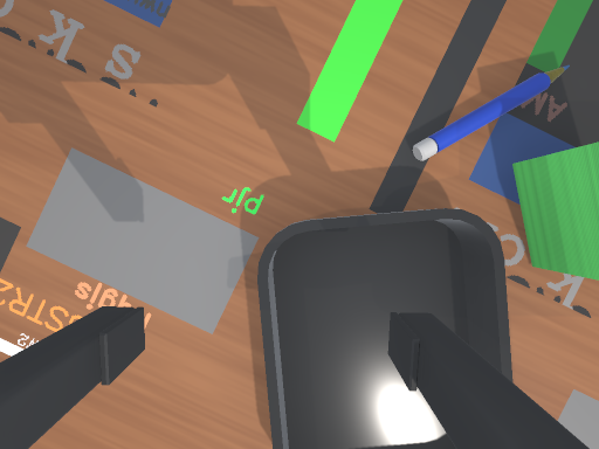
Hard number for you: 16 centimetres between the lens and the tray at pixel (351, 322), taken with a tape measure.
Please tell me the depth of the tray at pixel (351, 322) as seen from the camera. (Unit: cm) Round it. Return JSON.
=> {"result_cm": 16}
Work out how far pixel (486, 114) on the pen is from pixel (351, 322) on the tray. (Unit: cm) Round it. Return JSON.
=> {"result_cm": 14}
